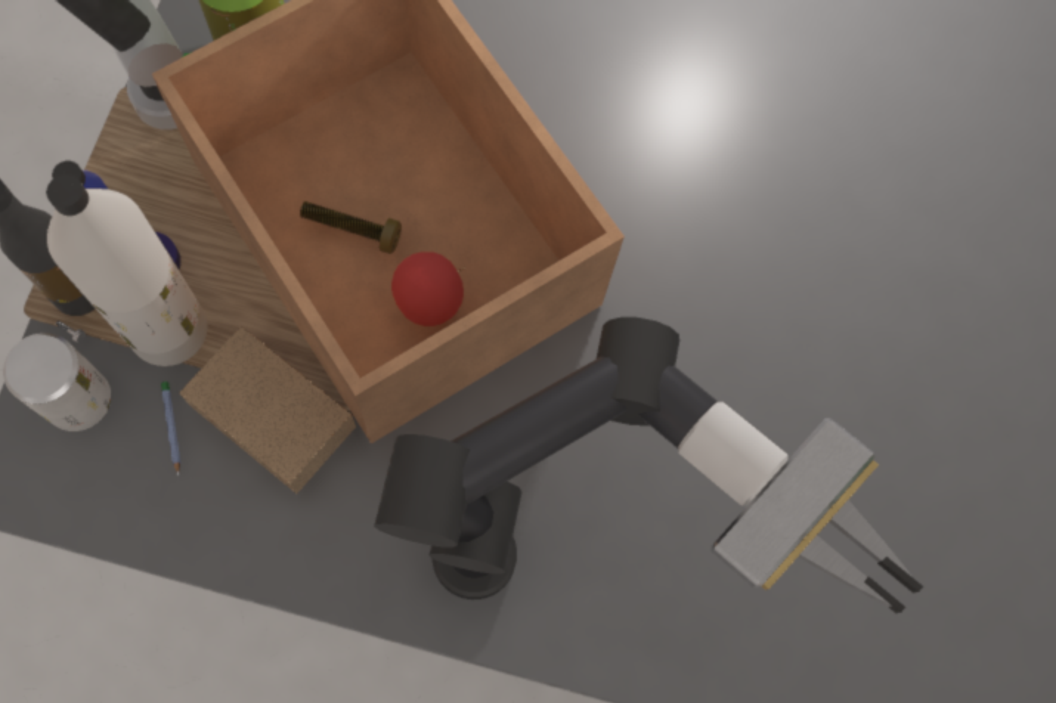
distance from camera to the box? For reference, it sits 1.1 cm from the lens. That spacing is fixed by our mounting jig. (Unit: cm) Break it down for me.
1.1 cm can't be right, so I'll go by the picture.
Real span: about 16.1 cm
Opposite edges: (210, 360), (327, 457)
Span in the image = sqrt((327 - 210)^2 + (457 - 360)^2) = 152 px
Focal length: about 1050 px
Distance = focal length * real span / span in the image = 1050 * 16.1 / 152 = 111.2 cm
